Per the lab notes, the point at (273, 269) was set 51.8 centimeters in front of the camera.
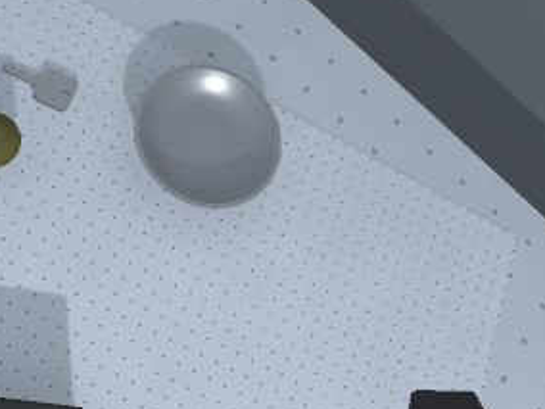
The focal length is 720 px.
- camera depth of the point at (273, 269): 51.8 centimeters
